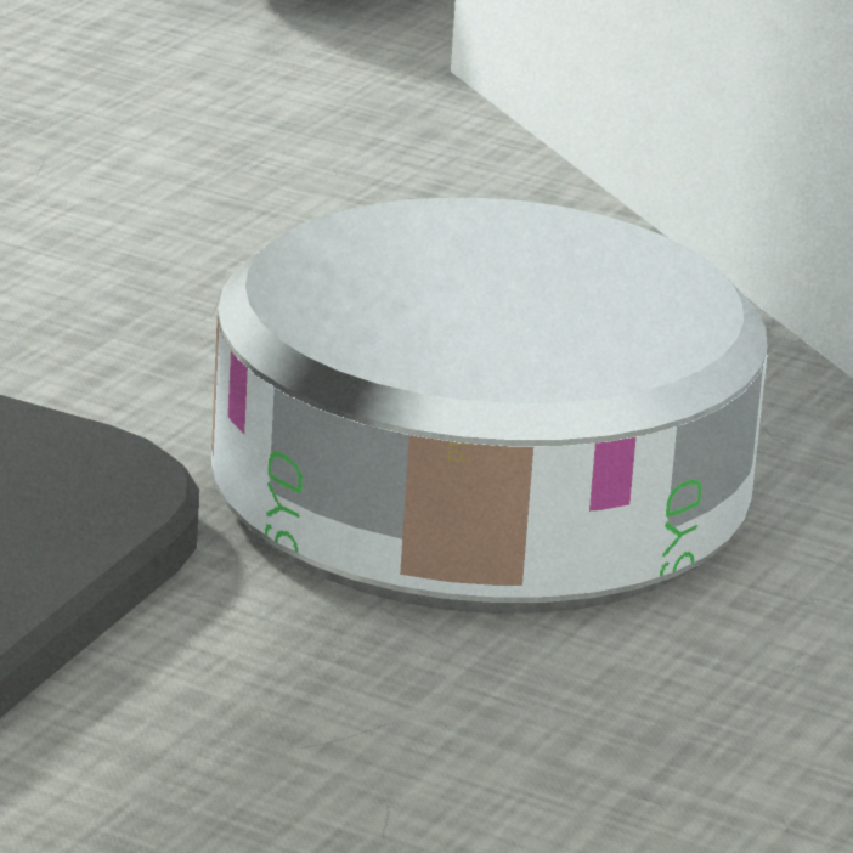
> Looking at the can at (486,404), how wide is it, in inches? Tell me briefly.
Around 3.3 in, I'd say.
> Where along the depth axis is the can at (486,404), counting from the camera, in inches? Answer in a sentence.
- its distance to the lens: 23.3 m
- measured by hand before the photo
That 23.3 m doesn't fit this picture. I'd estimate 23.3 in.
